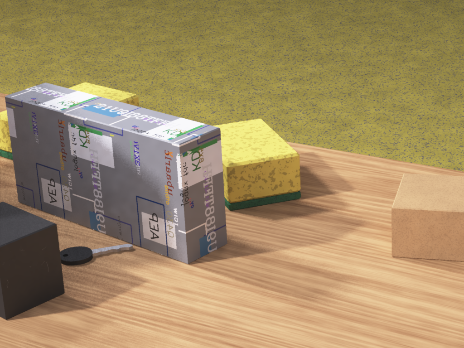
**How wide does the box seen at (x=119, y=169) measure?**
9.8 centimetres

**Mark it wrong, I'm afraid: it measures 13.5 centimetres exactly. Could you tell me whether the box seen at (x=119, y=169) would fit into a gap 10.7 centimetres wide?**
nope

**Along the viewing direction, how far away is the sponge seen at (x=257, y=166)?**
126.1 centimetres

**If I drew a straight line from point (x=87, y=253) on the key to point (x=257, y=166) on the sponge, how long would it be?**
20.6 centimetres

